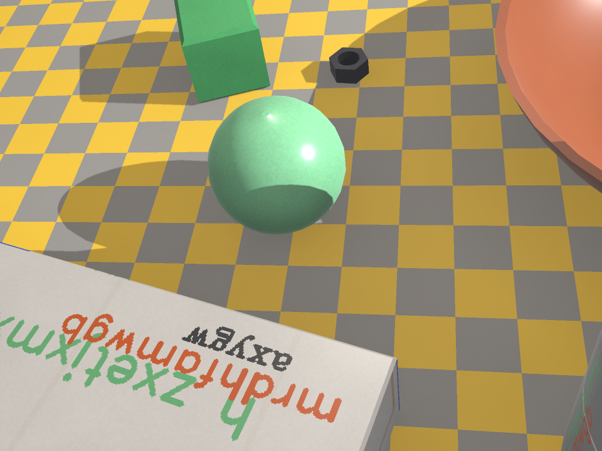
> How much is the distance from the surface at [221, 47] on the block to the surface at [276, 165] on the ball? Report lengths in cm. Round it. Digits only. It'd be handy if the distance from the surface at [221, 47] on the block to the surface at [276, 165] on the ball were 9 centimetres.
8
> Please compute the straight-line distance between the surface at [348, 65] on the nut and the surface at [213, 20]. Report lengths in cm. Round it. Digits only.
5
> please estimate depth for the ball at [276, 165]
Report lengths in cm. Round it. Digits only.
20
